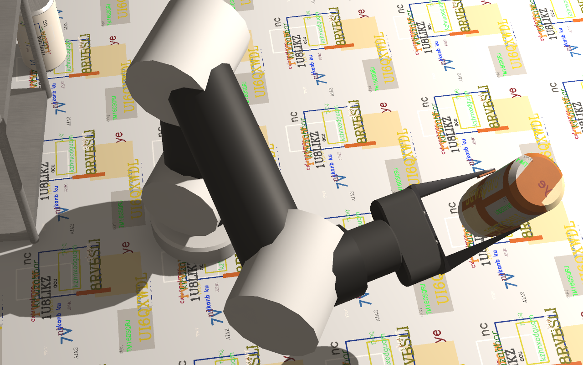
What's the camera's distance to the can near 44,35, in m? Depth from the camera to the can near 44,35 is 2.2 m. 2.2 m
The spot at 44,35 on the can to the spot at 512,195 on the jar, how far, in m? 1 m
